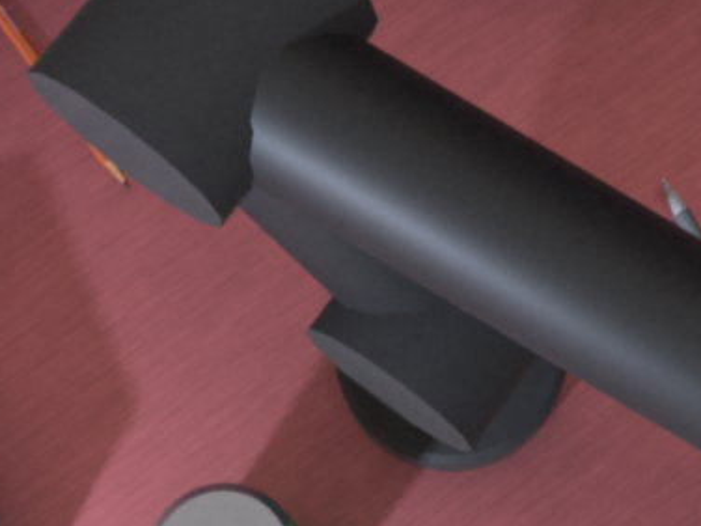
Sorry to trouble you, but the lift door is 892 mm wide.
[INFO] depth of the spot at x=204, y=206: 543 mm
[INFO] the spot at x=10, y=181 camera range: 812 mm
